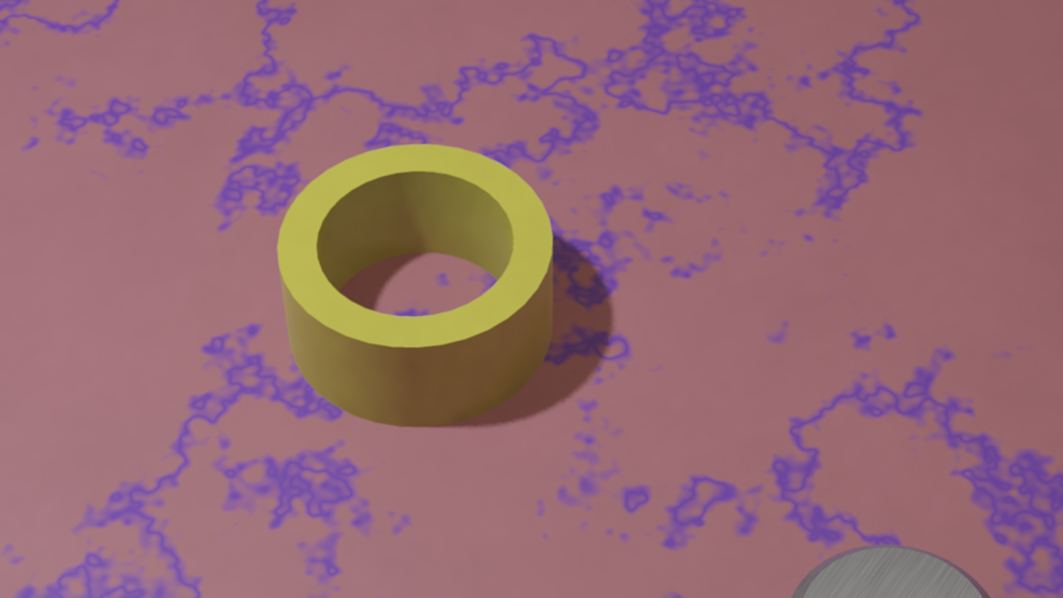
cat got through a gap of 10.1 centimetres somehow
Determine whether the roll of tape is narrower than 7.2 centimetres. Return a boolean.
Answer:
false
